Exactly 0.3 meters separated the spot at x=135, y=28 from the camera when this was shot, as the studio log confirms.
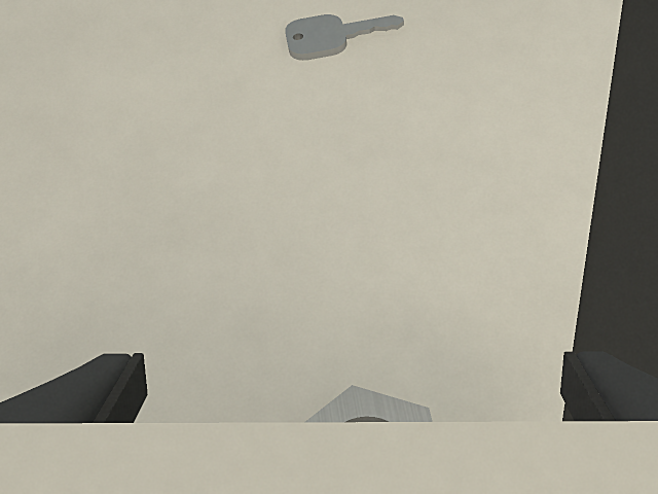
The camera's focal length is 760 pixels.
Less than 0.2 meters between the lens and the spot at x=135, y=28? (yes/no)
no
